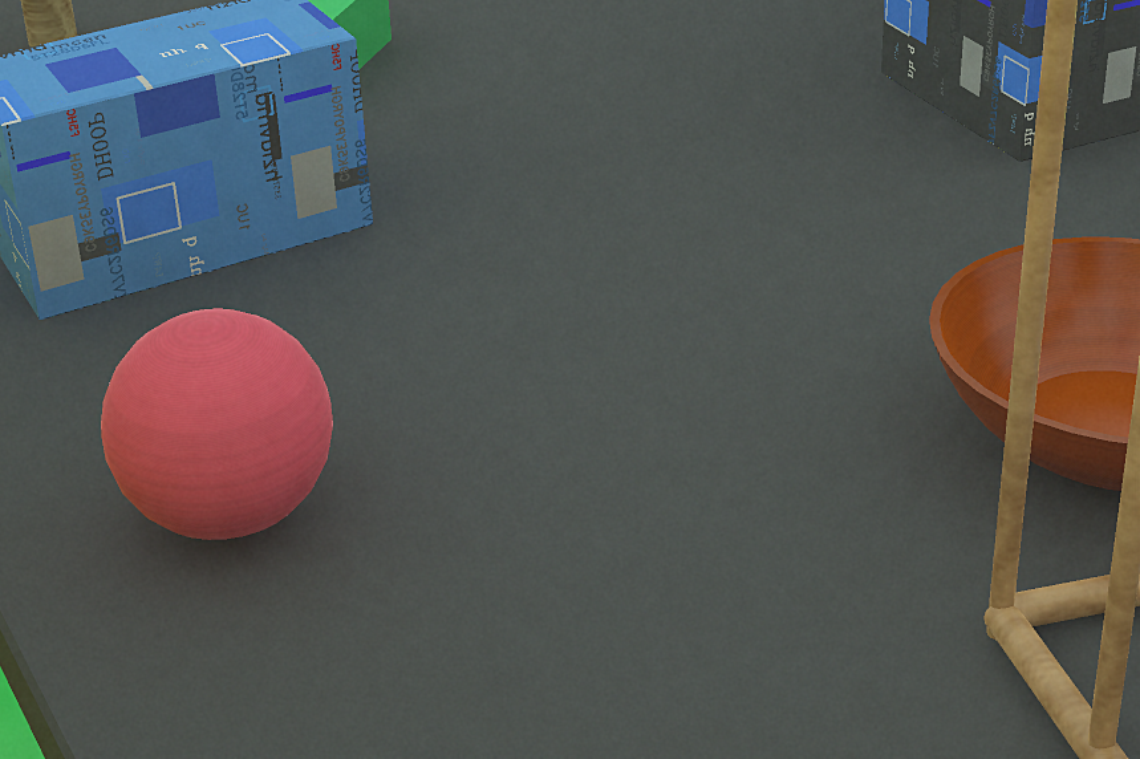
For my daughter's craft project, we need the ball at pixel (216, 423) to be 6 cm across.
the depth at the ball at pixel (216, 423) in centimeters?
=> 52 cm
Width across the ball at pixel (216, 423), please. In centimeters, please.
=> 6.5 cm
